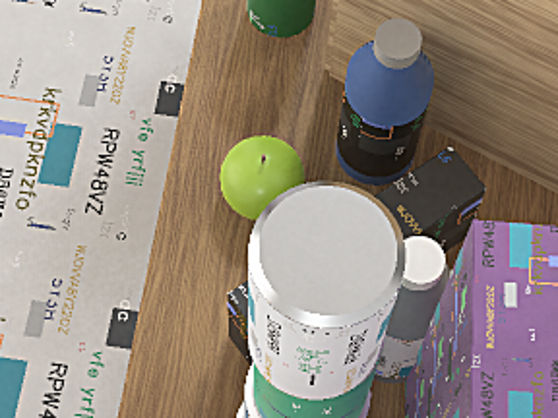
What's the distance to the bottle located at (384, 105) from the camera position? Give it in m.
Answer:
about 0.885 m
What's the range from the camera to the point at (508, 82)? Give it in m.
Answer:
about 0.904 m
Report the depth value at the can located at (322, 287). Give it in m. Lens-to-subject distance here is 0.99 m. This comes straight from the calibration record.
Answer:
0.99 m
